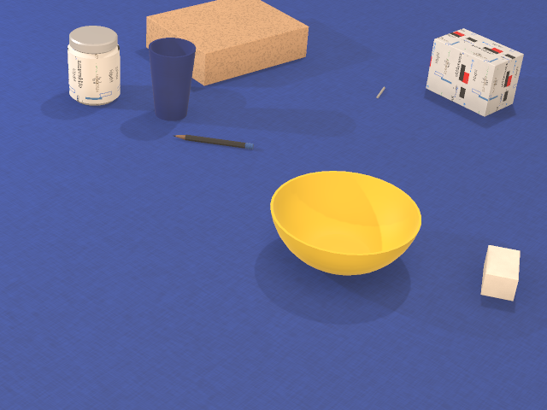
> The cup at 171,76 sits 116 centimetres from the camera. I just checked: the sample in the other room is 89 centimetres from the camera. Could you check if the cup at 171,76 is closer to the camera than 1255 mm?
yep
